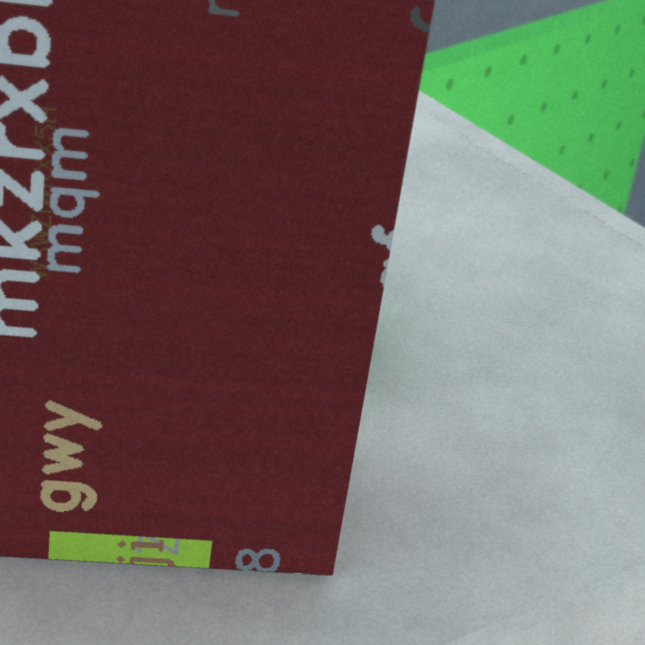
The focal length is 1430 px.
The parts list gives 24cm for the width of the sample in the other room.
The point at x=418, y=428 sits 31.6cm from the camera.
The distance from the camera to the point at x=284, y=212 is 22.9cm.
